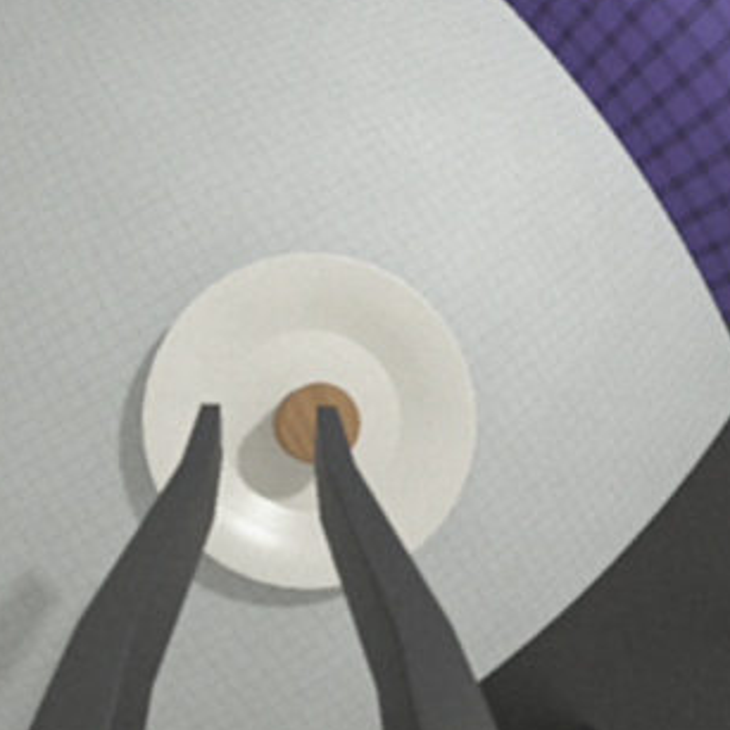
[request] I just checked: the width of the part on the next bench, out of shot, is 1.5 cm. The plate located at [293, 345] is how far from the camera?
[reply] Somewhere near 28.4 cm.
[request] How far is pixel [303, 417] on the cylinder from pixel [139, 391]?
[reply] roughly 9.2 cm
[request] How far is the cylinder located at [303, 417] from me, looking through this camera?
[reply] About 24.9 cm.
